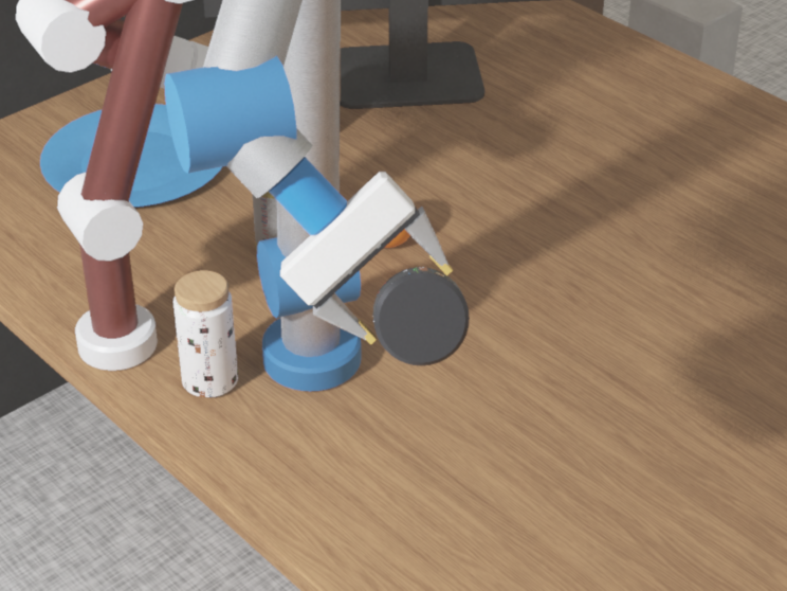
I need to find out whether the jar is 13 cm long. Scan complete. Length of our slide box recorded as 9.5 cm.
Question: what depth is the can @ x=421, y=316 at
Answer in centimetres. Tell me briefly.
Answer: The can @ x=421, y=316 sits about 142 cm away.

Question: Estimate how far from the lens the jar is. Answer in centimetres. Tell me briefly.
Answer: 178 cm from the camera.

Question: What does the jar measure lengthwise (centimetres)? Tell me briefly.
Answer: I'd put the jar at 15 cm.

